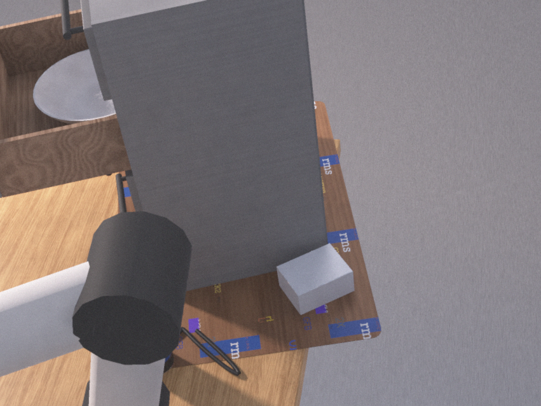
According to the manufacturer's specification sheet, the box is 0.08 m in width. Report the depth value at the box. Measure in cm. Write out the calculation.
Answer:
Actual span = 8.0 cm (as stated)
Edge pixels: (284, 292), (346, 264)
Span in pixels = sqrt((346 - 284)^2 + (292 - 264)^2) = 68 px
Focal length: about 940 px
Depth = focal length * actual span / span in pixels = 940 * 8.0 / 68 = 110.6 cm
